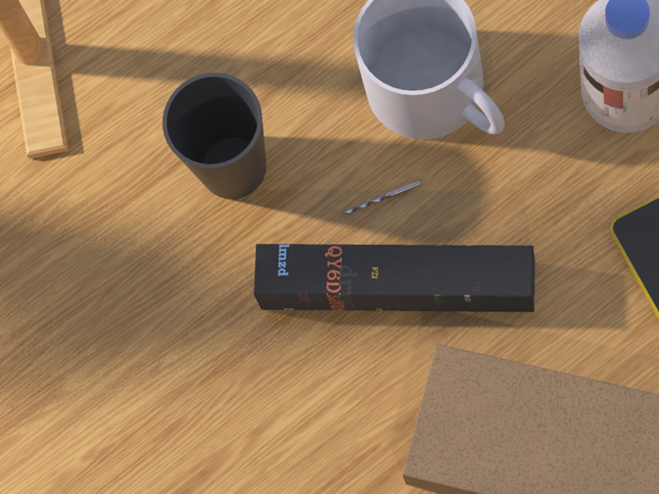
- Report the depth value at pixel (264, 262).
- 6.5 ft
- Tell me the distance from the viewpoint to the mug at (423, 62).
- 6.7 ft
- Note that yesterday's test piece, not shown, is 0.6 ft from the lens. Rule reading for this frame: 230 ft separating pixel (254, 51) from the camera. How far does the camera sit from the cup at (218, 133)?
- 6.7 ft
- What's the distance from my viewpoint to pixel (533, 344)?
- 6.5 ft
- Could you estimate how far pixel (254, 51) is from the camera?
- I think there's been a mix-up: it looks like 6.8 ft, not 230 ft.
